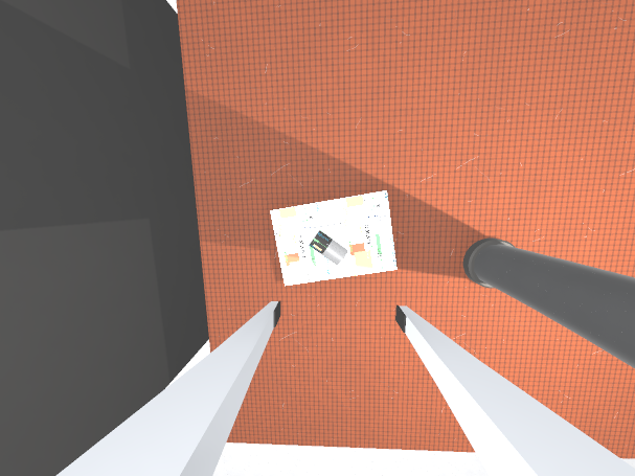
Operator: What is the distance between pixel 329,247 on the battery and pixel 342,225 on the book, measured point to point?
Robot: 5.3 centimetres
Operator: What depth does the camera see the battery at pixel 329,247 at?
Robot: 39.5 centimetres
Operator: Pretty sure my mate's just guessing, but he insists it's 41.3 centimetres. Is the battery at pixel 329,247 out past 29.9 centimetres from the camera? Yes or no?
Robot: yes
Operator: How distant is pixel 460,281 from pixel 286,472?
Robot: 203 centimetres
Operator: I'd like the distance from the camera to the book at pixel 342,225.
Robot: 42.1 centimetres
